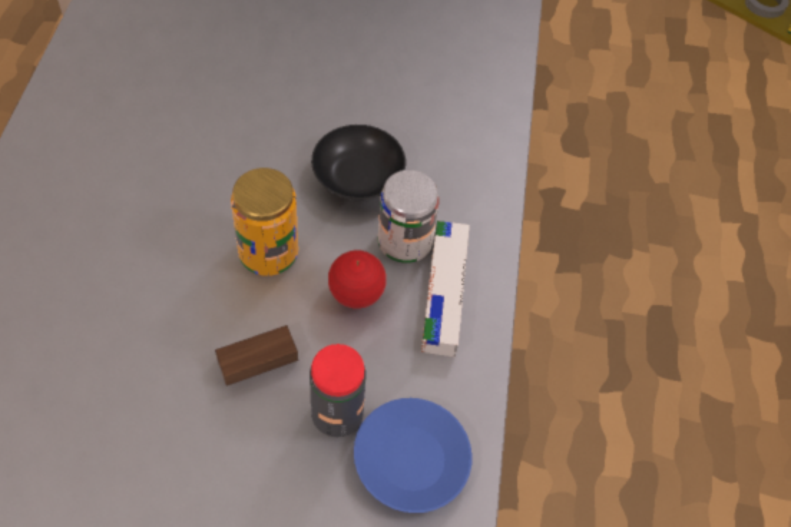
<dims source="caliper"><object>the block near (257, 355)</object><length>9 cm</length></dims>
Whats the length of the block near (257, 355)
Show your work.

Physical size ≈ 9.0 cm (from the question)
There's nothing to calculate: the length is 9.0 cm.
